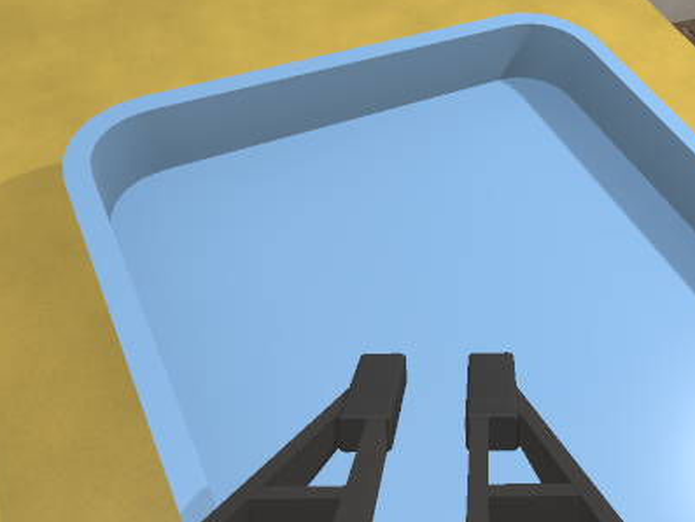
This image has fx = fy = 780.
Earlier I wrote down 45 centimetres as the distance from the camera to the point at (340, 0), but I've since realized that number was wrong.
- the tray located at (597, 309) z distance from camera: 23 centimetres
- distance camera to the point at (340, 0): 33 centimetres
